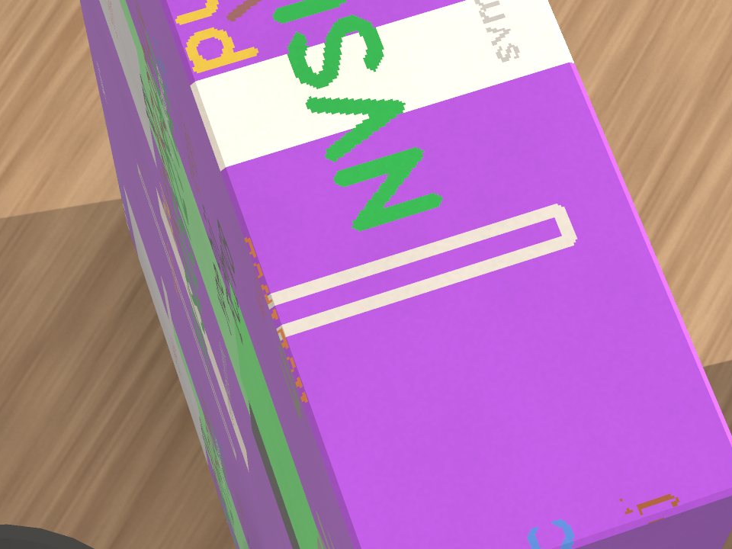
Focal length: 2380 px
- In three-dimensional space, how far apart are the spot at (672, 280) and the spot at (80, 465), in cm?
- Looks like 17 cm.
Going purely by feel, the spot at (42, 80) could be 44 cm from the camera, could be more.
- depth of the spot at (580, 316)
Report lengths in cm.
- 32 cm from the camera.
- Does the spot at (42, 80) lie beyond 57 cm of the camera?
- yes
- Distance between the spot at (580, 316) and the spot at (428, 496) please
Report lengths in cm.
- Straight line: 3 cm.
